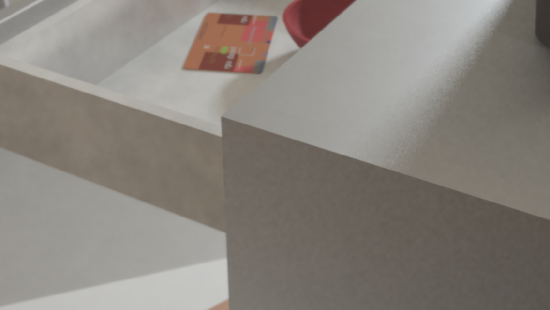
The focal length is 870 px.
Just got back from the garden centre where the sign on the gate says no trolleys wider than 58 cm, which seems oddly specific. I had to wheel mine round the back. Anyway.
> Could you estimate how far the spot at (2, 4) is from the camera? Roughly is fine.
234 cm
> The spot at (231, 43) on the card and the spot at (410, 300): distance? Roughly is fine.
29 cm
